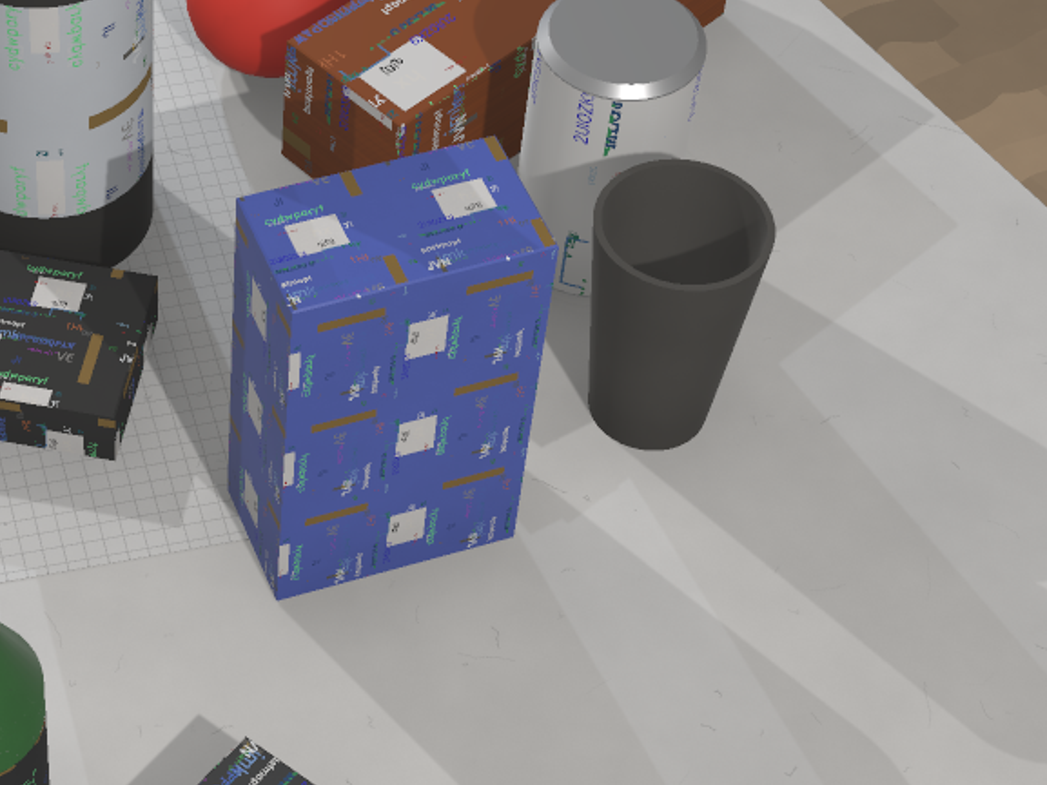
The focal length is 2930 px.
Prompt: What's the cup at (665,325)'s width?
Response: 5.8 cm wide.

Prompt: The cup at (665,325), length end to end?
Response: 11.6 cm or so.

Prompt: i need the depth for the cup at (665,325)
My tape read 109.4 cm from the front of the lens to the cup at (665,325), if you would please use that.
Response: 109.4 cm from the camera.

